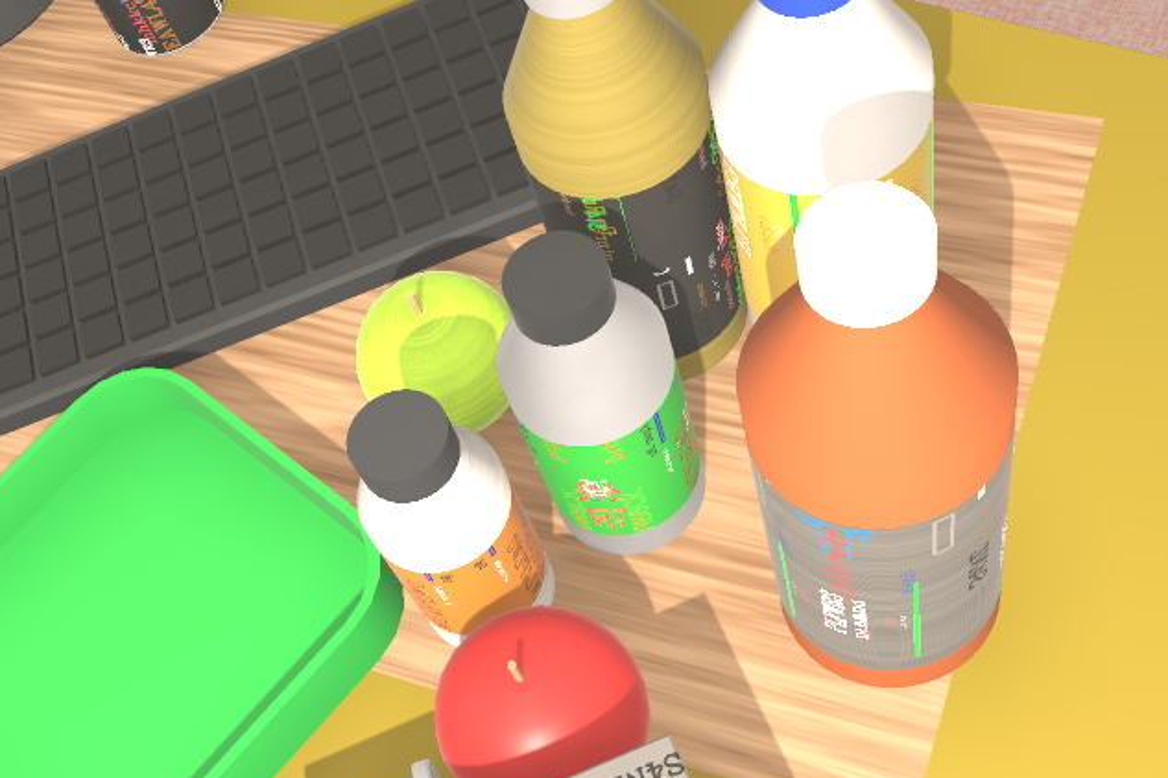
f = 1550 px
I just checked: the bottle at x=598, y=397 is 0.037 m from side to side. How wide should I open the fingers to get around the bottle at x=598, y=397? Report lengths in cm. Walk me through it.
Actual span = 3.7 cm (given)
No estimate is needed, so the answer is 3.7 cm.
